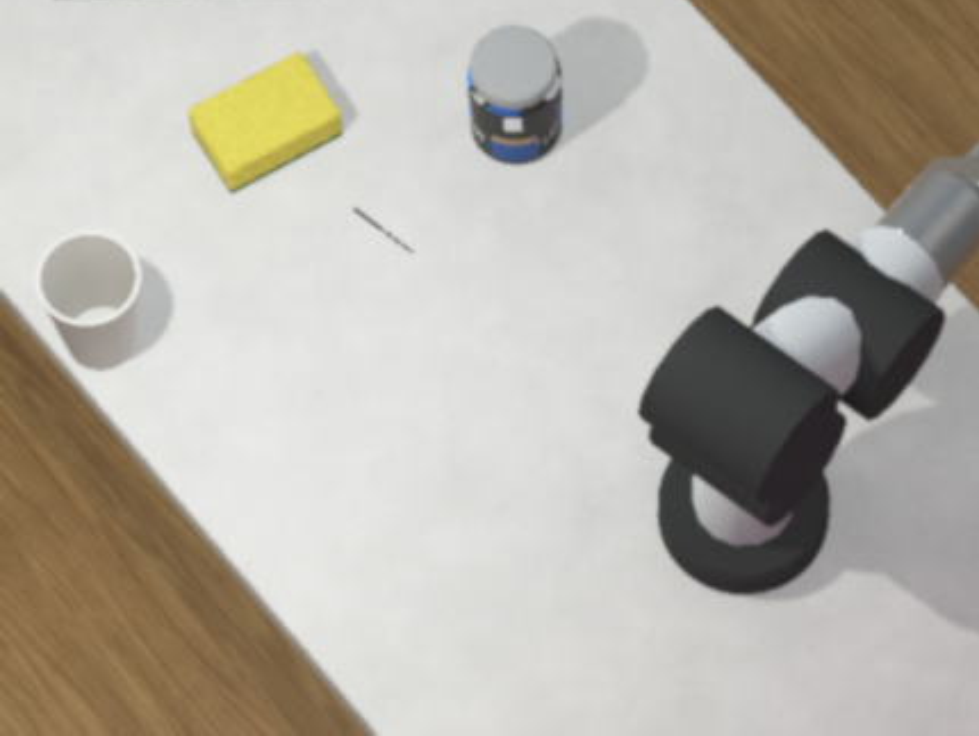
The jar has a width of 7 cm.
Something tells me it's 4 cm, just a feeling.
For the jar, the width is 7 cm.
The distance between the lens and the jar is 380 cm.
